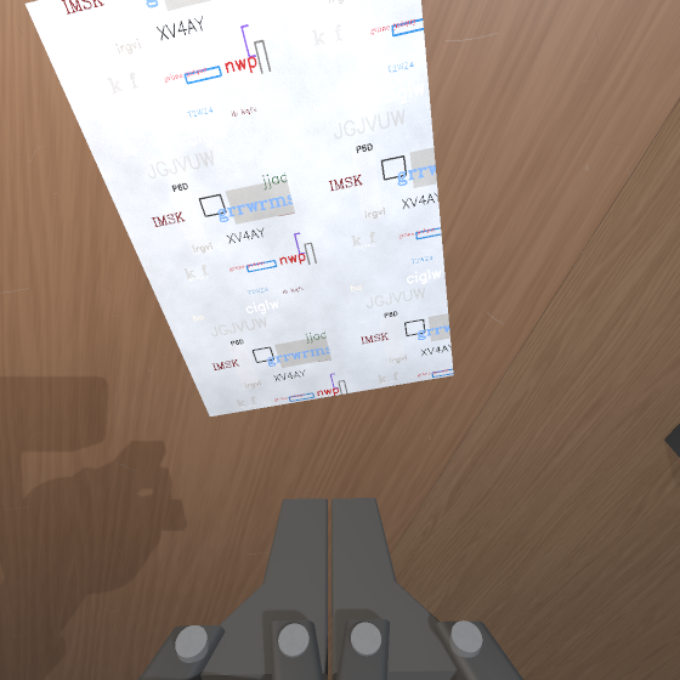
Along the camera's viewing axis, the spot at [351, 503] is 9.6 cm out.
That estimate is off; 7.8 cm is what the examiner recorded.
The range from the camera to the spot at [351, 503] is 7.8 cm.
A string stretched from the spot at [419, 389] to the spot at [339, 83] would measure 19.3 cm.
